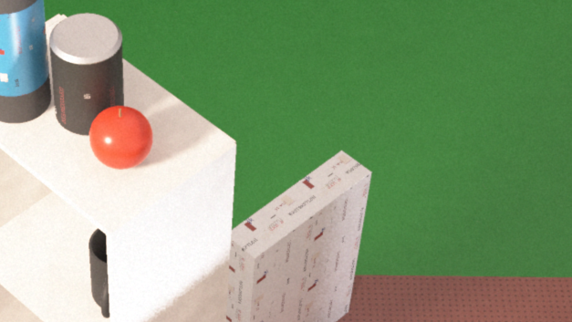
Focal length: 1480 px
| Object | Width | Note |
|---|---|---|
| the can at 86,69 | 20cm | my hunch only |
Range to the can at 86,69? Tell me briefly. Somewhere near 149cm.
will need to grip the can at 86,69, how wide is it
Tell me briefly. It's about 7cm across.
